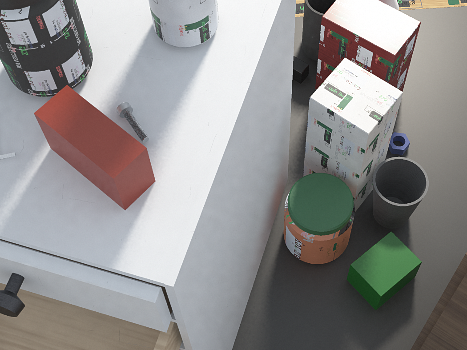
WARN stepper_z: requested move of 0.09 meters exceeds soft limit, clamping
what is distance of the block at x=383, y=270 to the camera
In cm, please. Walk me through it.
True span: about 8.0 cm
Edge pixels: (358, 291), (408, 248)
Span in pixels = sqrt((408 - 358)^2 + (291 - 248)^2) = 66 px
Focal length: about 790 px
Distance from the camera = focal length * true span / span in pixels = 790 * 8.0 / 66 = 95.8 cm
